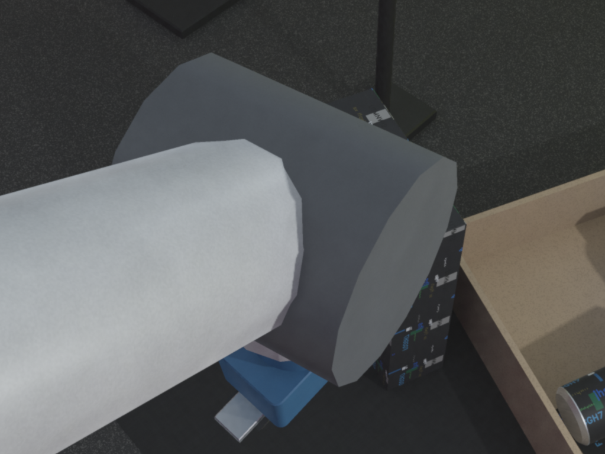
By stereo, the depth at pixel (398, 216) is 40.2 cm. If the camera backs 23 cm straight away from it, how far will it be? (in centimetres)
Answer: 63.2
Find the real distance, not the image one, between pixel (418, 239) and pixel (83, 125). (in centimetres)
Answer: 117.5
